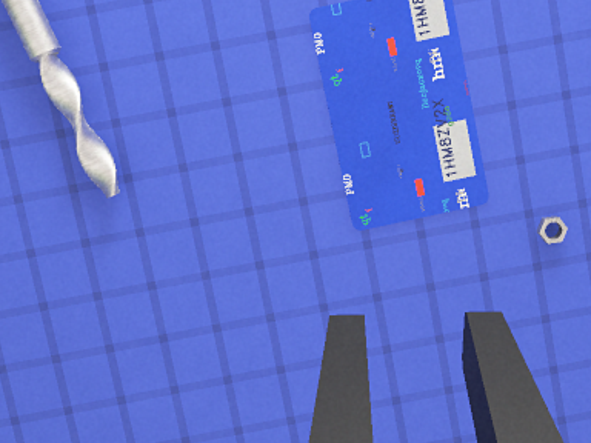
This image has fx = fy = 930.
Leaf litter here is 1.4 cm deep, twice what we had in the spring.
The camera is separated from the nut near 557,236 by 35.9 cm.
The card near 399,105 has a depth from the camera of 35.5 cm.
